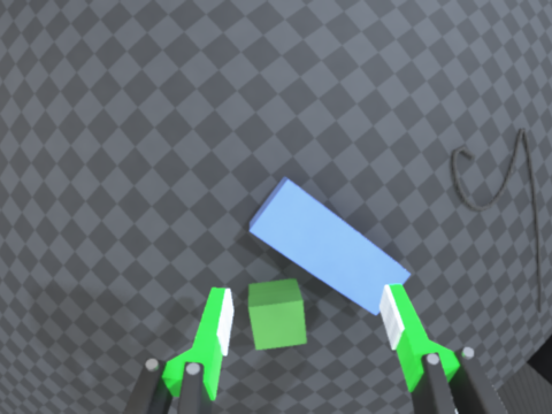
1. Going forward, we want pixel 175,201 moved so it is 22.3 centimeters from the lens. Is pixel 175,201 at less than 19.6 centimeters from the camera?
yes
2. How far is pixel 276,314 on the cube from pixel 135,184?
approximately 10.5 centimeters
